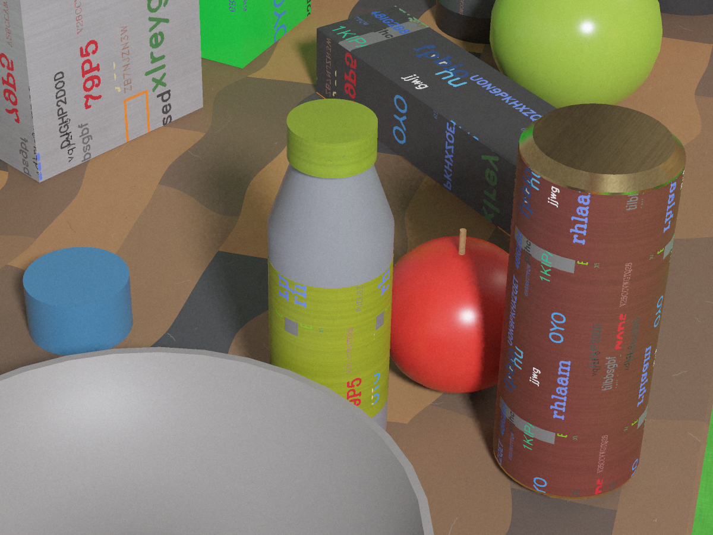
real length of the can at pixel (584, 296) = 139 millimeters.
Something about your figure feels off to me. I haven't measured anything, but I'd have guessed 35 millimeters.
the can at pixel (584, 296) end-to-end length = 139 millimeters.
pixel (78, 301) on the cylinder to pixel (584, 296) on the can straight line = 209 millimeters.
